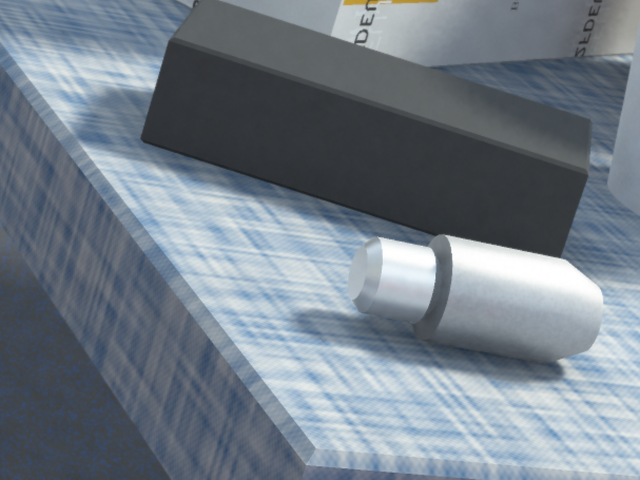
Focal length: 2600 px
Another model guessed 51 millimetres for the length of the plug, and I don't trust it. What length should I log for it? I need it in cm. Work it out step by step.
Depth ~ 45.9 cm
Edge pixels: (350, 271), (601, 321)
Apparent size = sqrt((601 - 350)**2 + (321 - 271)**2) = 256 px
Physical size = depth * apparent size / focal length = 45.9 * 256 / 2600 = 4.5 cm
